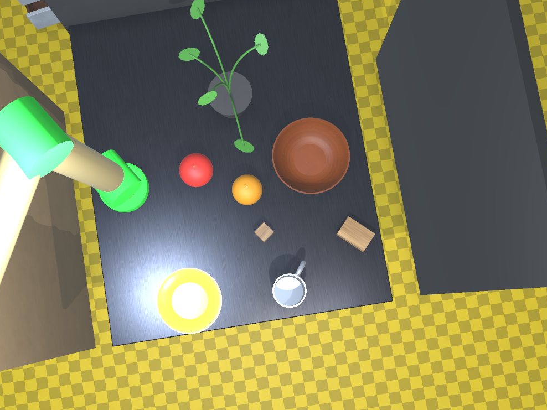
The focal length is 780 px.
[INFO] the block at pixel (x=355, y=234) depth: 5.6 feet
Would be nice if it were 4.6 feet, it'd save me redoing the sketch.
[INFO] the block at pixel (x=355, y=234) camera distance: 5.6 feet
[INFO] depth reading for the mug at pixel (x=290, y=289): 5.6 feet
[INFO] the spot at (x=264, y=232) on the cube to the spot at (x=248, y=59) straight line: 1.3 feet
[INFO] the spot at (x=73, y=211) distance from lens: 7.9 feet
